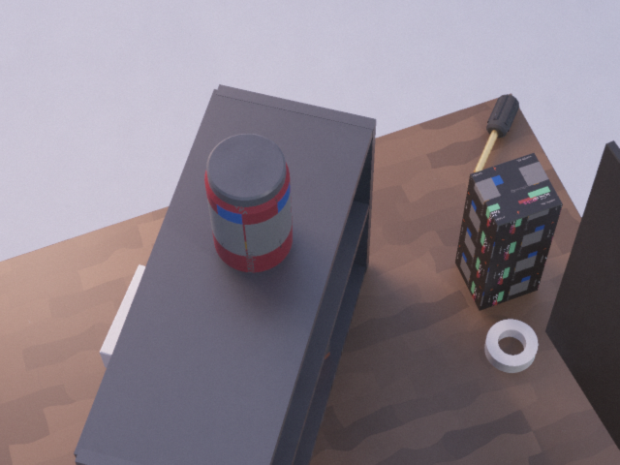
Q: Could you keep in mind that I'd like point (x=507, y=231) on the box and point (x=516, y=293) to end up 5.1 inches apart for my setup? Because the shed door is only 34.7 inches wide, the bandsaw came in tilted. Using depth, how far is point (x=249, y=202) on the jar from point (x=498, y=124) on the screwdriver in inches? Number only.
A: 23.5
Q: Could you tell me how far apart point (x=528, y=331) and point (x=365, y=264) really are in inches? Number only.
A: 8
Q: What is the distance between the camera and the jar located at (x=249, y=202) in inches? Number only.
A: 44.5
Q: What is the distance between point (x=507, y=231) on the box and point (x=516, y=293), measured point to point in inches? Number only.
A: 6.6
